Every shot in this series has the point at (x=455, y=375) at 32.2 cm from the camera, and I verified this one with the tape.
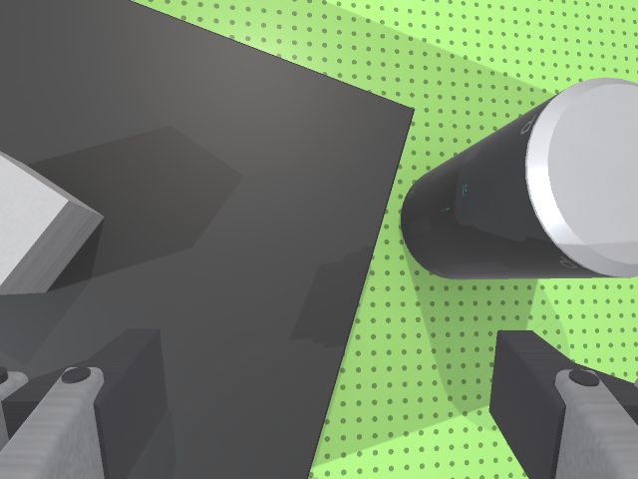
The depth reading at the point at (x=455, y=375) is 32.2 cm.
